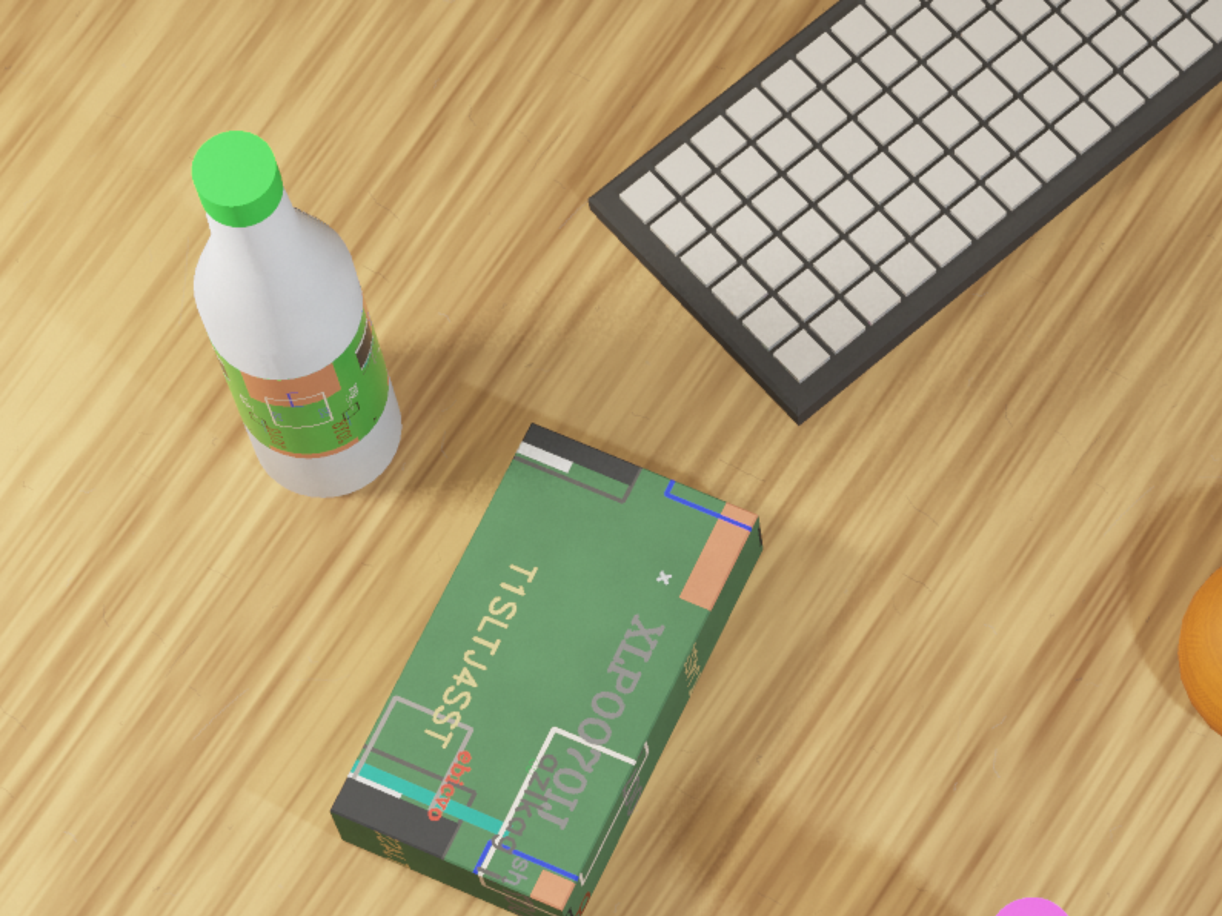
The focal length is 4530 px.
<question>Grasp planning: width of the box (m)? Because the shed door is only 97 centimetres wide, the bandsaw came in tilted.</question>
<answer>Around 0.1m.</answer>
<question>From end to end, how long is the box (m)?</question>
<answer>Around 0.18m.</answer>
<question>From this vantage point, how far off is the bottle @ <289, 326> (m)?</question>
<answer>Around 1.67m.</answer>
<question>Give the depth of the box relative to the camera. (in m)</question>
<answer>Around 1.74m.</answer>
